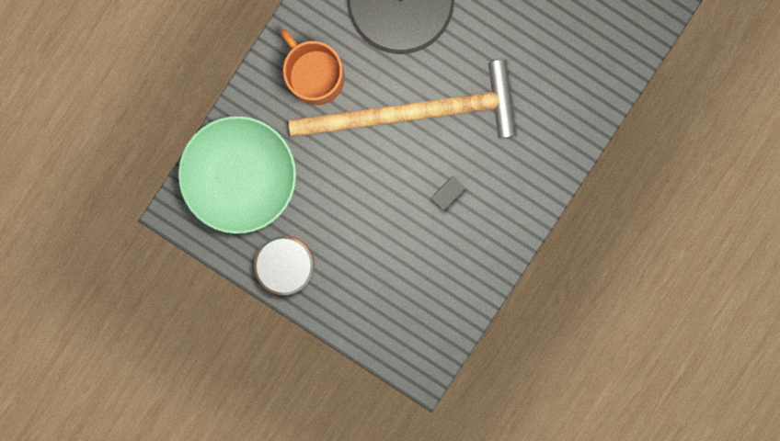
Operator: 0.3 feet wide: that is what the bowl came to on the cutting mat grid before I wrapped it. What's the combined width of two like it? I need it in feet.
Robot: 0.6 feet
